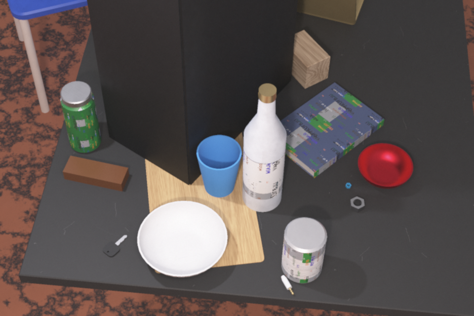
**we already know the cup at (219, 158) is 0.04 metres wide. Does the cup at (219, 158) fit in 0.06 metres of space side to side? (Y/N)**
Y

